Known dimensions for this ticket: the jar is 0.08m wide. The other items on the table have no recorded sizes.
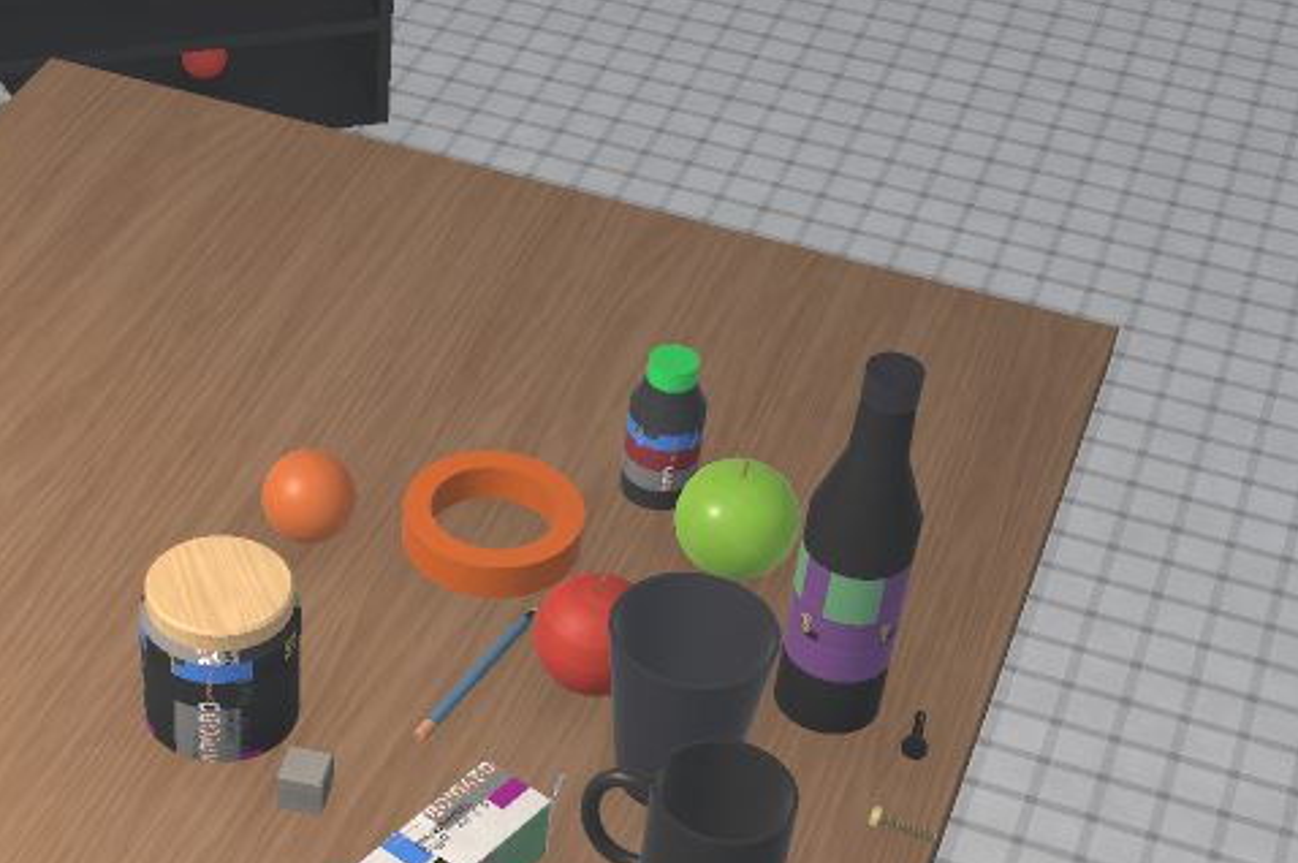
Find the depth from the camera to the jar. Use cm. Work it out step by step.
Physical size ≈ 8.0 cm (your figure)
Edge pixels: (142, 648), (300, 648)
Apparent size = 300 - 142 = 158 px
Focal length ≈ 2590 px
Distance from the camera = focal length · physical size / apparent size = 2590 · 8.0 / 158 = 131.1 cm
